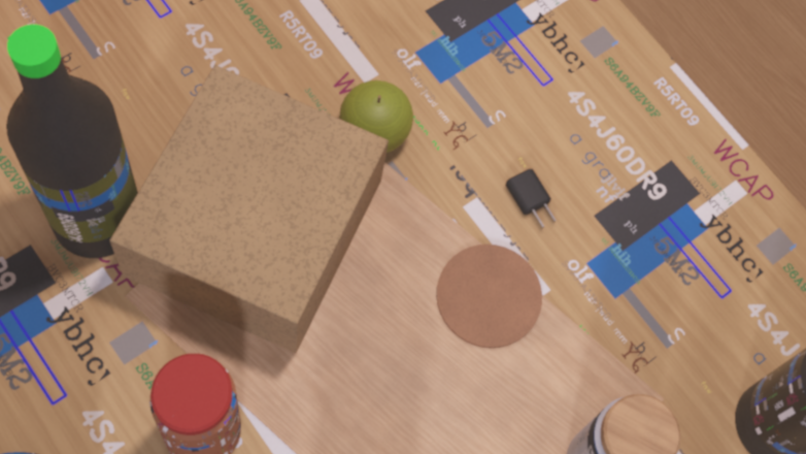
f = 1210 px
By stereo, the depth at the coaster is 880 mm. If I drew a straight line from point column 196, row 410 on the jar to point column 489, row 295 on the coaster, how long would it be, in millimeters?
roughly 247 mm
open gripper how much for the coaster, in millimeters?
roughly 77 mm
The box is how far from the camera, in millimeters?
roughly 808 mm
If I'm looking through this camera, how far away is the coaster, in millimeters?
880 mm
